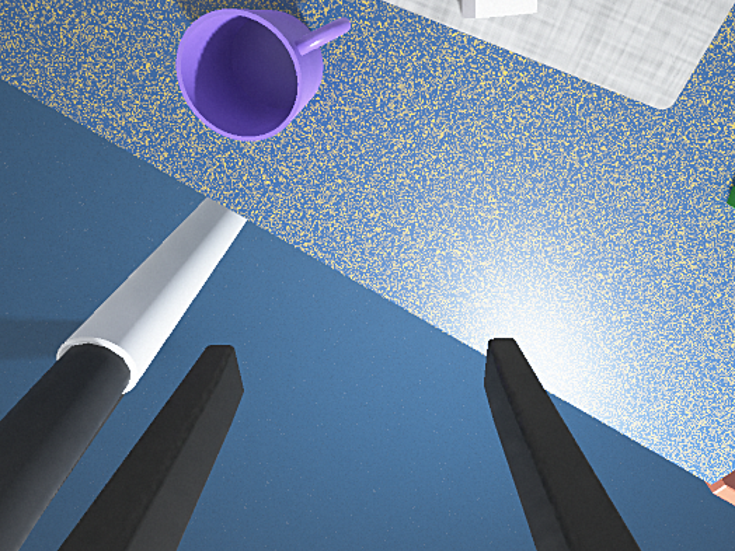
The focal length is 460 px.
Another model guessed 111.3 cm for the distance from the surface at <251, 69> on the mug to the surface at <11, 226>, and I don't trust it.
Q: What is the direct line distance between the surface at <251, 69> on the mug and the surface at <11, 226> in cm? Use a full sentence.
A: The distance from the surface at <251, 69> on the mug to the surface at <11, 226> is 152.7 cm.
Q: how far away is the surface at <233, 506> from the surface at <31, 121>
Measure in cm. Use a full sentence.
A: In the real scene, the surface at <31, 121> and the surface at <233, 506> are separated by 179.8 cm, point to point.
